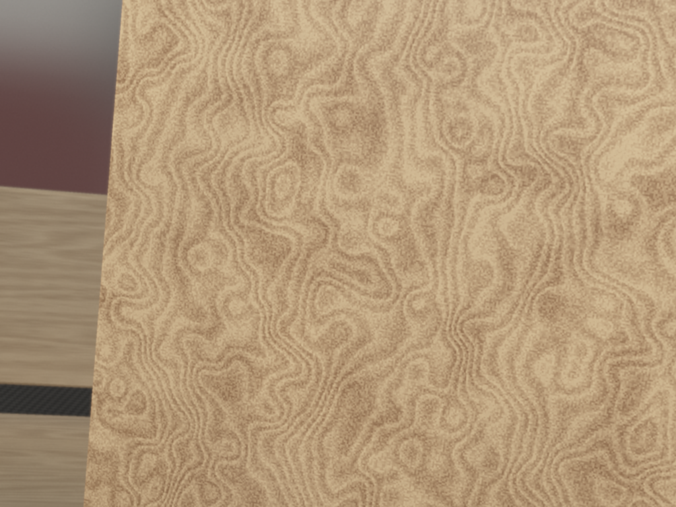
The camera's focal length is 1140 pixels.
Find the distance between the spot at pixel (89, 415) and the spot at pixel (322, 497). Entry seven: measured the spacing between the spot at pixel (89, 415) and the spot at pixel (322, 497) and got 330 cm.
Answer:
No need to estimate: it's 330 cm.
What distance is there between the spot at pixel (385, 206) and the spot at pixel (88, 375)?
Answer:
It comes to 182.2 cm.
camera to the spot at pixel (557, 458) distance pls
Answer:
The camera is 30.9 cm from the spot at pixel (557, 458).
